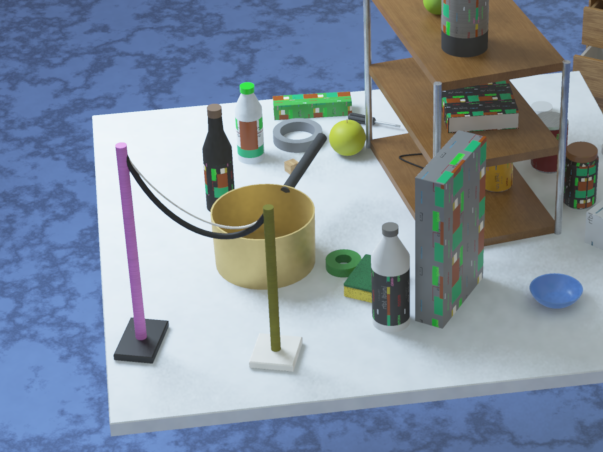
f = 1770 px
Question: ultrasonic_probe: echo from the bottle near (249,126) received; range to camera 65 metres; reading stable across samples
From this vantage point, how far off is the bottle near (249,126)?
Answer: It looks closer to 3.7 metres, so I'd double-check that 65 metres.

